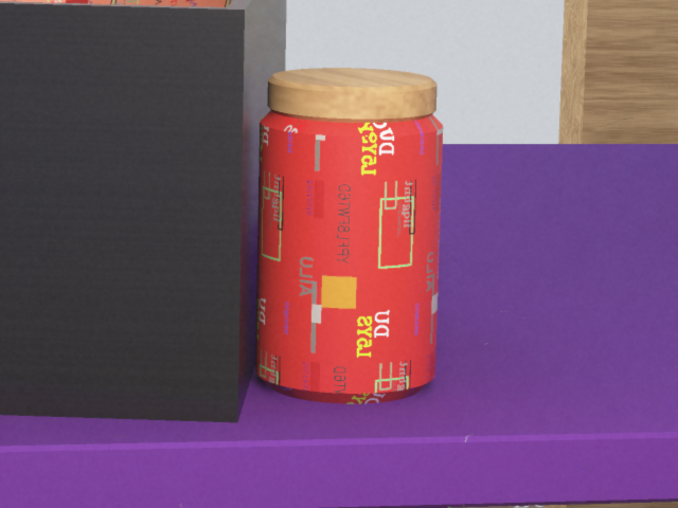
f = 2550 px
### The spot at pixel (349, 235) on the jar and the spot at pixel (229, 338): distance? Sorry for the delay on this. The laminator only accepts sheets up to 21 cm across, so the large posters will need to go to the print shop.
It's about 6.8 cm.

